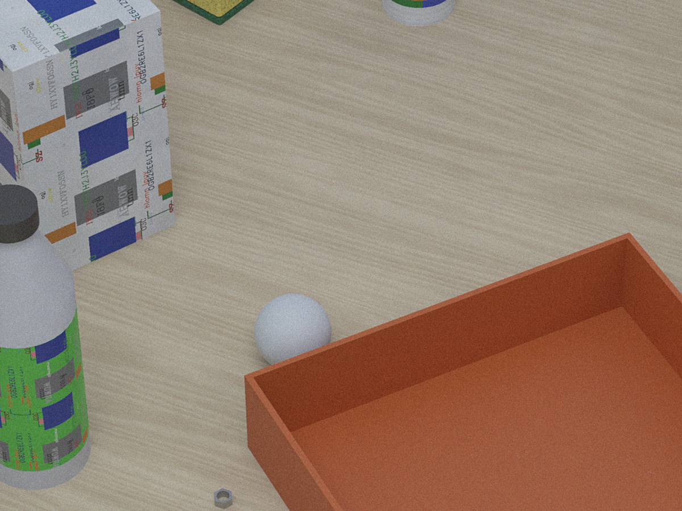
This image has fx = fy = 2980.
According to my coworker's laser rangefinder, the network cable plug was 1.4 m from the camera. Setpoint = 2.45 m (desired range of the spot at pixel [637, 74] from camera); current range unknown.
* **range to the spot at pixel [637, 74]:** 1.86 m
